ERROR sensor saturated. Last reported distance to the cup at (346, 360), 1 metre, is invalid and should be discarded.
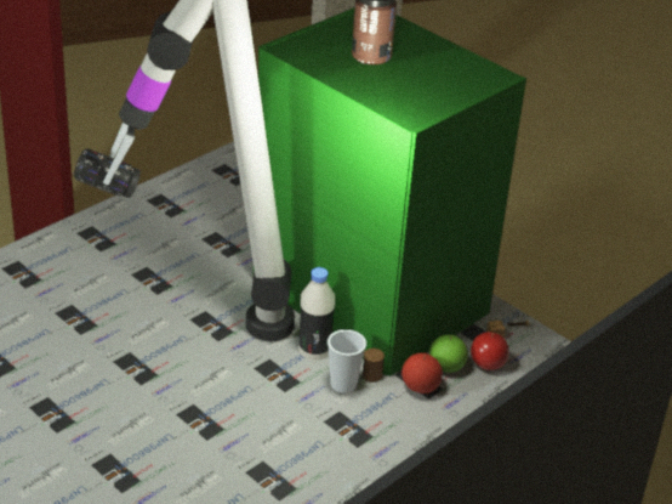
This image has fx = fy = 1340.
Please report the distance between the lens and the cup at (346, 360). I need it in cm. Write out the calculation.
Real span ~ 11.6 cm
Opposite edges: (347, 330), (347, 391)
Apparent span = 391 - 330 = 61 px
Depth = focal length * real span / apparent span = 1340 * 11.6 / 61 = 254.8 cm
